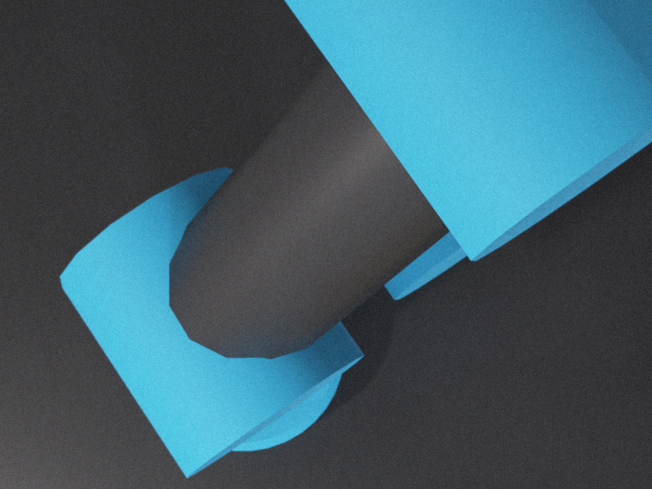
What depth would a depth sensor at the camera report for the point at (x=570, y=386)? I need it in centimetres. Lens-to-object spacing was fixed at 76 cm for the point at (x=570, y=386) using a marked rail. 76 cm
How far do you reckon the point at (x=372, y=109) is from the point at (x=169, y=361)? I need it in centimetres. approx. 18 cm
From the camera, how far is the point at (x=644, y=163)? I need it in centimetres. approx. 78 cm
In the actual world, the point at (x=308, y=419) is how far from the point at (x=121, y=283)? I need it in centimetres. approx. 26 cm
